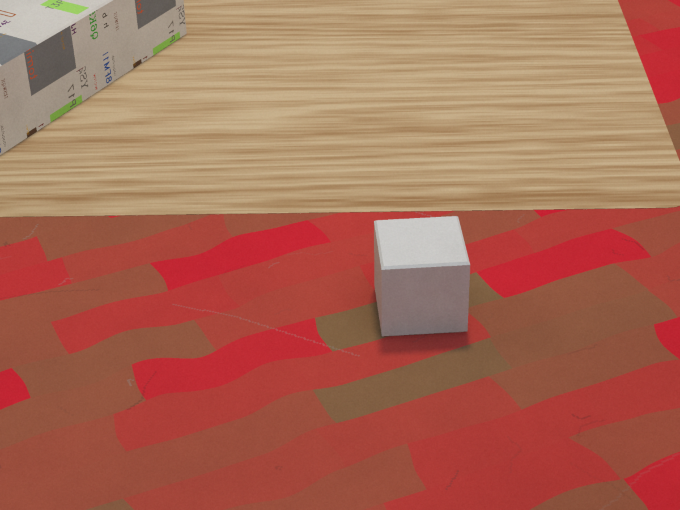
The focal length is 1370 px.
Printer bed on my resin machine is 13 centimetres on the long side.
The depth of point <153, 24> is 61.4 centimetres.
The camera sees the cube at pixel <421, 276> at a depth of 43.5 centimetres.
